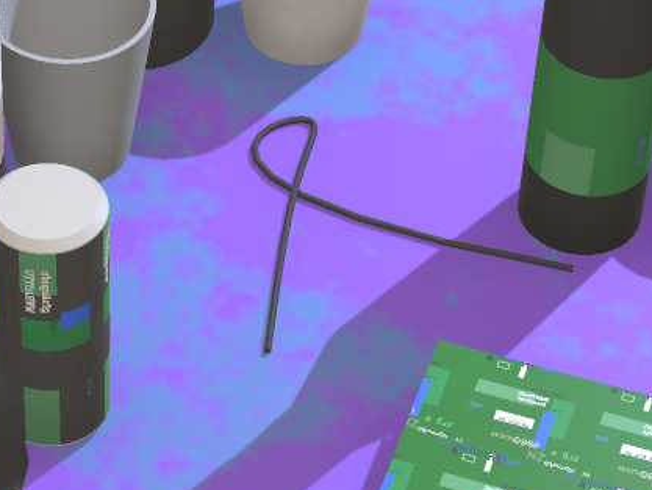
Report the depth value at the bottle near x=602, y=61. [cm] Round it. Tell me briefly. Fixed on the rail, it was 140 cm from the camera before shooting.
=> The z-distance from the camera to the bottle near x=602, y=61 is 140 cm.
